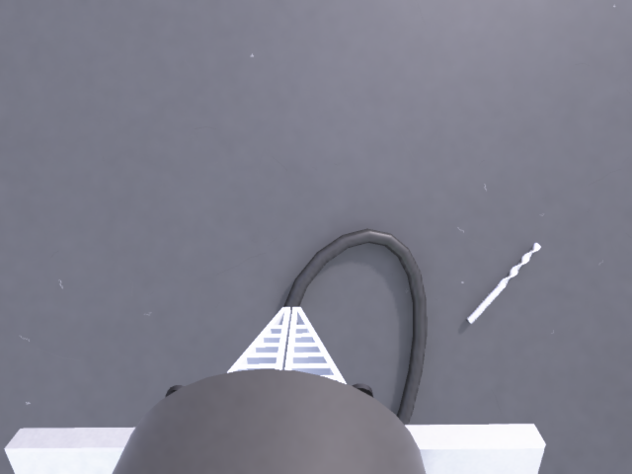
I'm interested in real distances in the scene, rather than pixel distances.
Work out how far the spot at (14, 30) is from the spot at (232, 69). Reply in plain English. Roughly 3 in.
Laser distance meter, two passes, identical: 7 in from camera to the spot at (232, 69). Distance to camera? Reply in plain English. Using the given value, 7 in.
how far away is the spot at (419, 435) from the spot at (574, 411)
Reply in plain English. I get 7 in.
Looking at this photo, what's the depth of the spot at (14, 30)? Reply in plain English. It's 6 in away.
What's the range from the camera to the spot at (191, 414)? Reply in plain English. 3 in from the camera.
